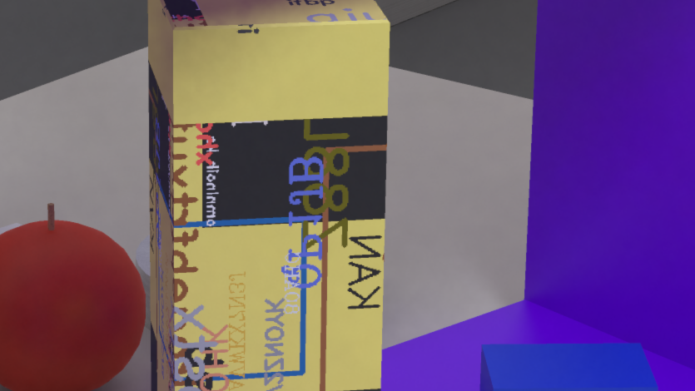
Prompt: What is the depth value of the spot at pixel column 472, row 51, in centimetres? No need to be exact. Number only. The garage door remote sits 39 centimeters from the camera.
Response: 387

